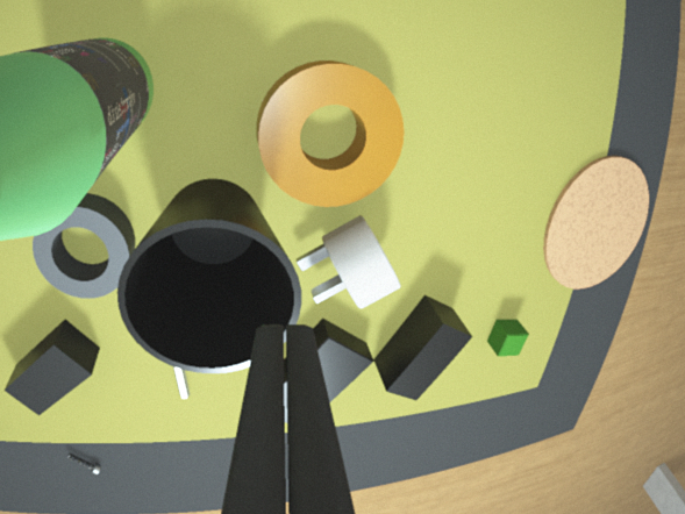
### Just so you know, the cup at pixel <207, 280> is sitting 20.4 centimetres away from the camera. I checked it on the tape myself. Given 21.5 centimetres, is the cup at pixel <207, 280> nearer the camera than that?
Yes

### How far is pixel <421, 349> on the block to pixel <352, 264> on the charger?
7.5 centimetres

